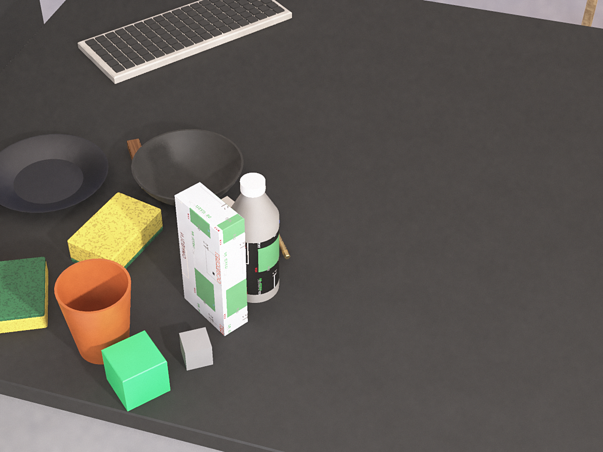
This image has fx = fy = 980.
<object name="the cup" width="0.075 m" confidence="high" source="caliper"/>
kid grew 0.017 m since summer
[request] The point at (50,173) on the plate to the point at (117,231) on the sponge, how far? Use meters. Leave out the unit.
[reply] 0.192
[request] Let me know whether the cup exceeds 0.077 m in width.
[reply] No.
